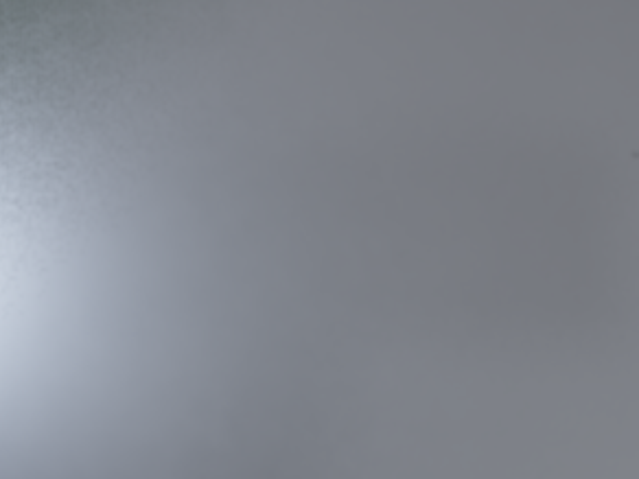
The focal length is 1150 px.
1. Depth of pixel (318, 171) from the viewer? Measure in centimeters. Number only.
16.9
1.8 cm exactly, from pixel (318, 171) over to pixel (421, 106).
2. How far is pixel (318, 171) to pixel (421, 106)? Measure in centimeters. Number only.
1.8
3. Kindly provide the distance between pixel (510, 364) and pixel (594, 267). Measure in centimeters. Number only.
1.7
